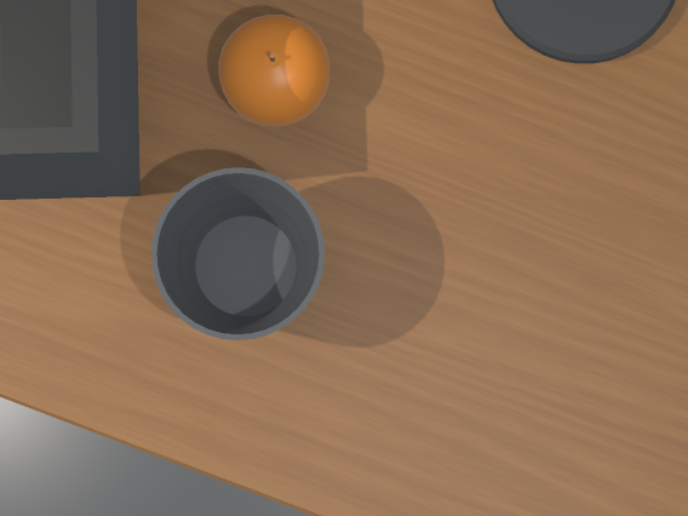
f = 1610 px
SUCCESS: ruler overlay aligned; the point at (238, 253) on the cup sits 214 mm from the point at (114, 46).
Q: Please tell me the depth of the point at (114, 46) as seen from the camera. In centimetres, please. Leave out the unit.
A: 116.9
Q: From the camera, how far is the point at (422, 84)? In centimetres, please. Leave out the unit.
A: 131.8
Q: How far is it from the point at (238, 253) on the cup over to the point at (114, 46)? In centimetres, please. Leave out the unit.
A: 21.4
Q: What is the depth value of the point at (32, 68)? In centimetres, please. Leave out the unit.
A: 131.1
